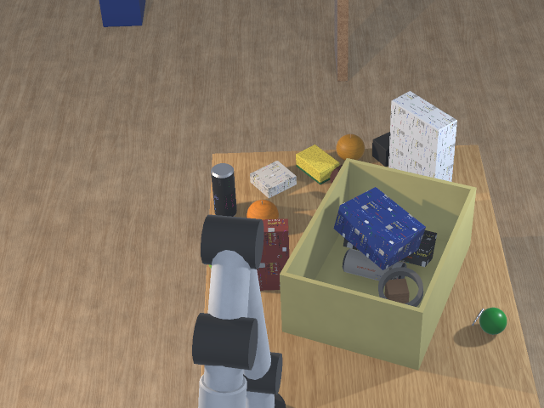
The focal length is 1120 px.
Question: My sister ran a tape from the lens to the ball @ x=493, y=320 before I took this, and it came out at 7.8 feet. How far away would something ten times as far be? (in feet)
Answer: 78

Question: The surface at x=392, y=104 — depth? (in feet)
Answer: 8.9

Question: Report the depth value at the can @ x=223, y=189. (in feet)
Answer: 8.7

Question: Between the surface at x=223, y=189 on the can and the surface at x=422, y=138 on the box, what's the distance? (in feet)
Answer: 1.6

